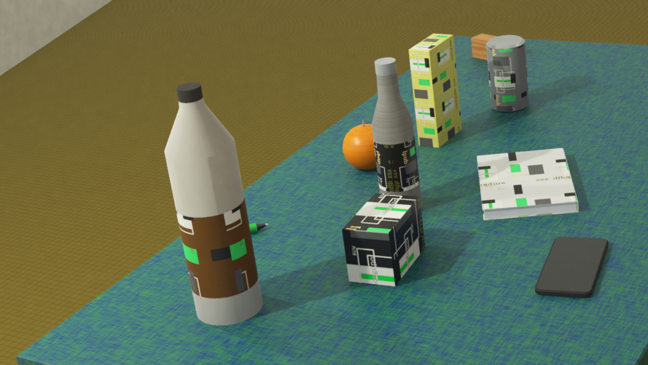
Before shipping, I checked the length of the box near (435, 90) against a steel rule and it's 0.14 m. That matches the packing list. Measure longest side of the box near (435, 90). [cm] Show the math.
True size = 14.0 cm (from the question)
So the length is 14.0 cm.
